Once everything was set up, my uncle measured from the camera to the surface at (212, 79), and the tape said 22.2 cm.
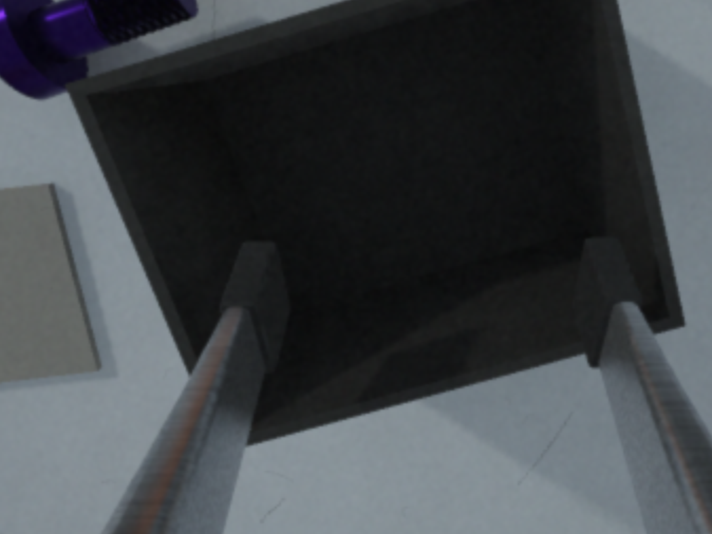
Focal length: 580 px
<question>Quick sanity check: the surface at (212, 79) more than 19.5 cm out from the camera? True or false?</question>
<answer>True.</answer>
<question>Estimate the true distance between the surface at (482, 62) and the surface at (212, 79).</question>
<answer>Around 10.3 cm.</answer>
